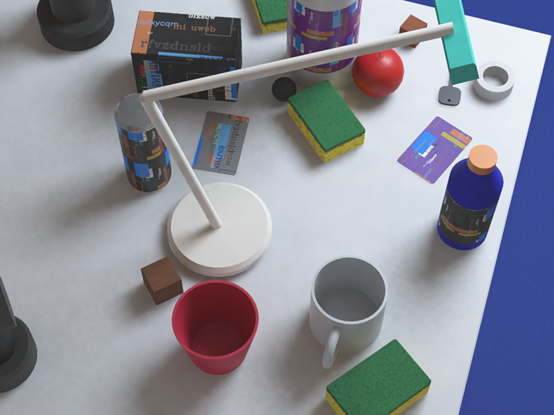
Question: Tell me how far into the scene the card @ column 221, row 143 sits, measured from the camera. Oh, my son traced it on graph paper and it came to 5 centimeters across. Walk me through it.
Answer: Actual size = 5.0 cm (from the question)
Opposite edges: (199, 137), (242, 148)
Size in the image = √((242 - 199)² + (148 - 137)²) = 44 px
Focal length ≈ 1120 px
Depth = focal length × actual size / size in the image = 1120 × 5.0 / 44 = 127.3 cm
